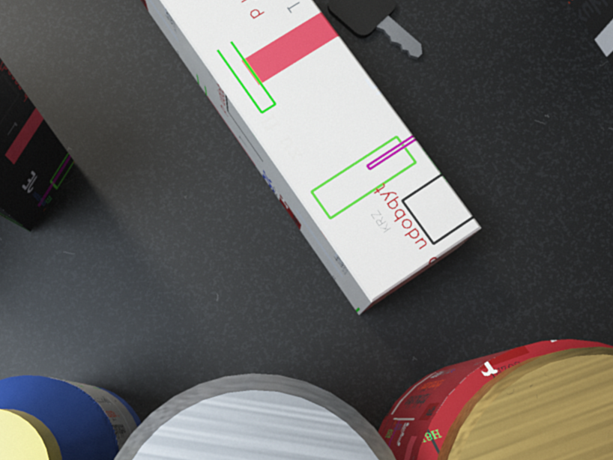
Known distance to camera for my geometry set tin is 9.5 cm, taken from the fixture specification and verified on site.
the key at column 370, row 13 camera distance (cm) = 32.9
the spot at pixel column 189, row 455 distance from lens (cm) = 18.5
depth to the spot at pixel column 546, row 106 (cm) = 32.8
